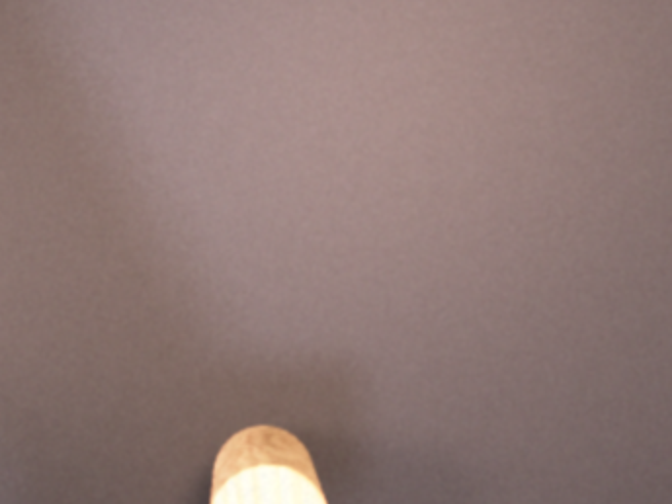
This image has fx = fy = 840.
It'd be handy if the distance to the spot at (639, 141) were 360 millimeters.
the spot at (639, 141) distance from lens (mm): 275
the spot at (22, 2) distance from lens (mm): 253
